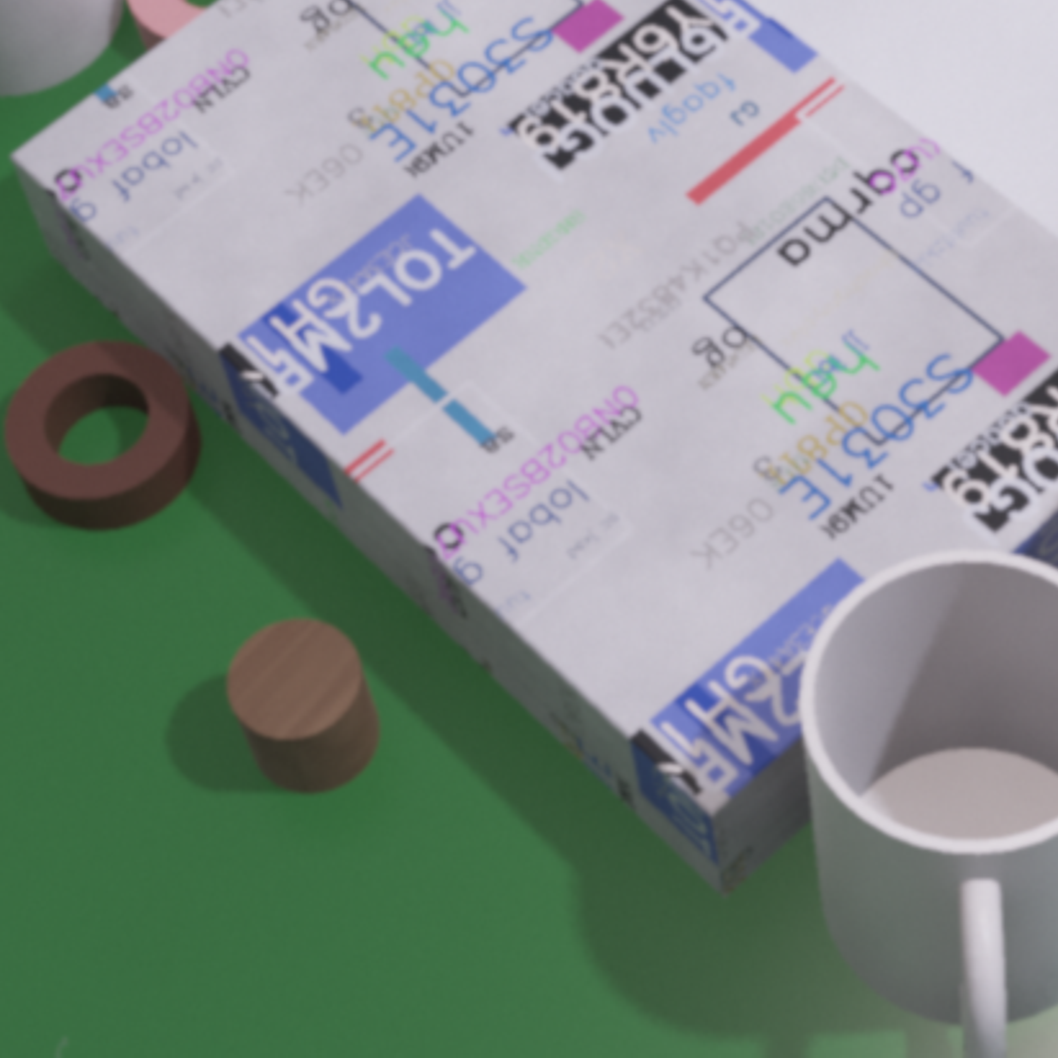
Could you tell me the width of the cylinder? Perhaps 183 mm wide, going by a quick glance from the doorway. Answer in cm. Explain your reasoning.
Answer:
Distance ≈ 90.5 cm
Edge pixels: (242, 731), (364, 682)
Apparent span = sqrt((364 - 242)^2 + (731 - 682)^2) = 131 px
Focal length ≈ 3310 px
Actual span = distance * apparent span / focal length = 90.5 * 131 / 3310 = 3.6 cm
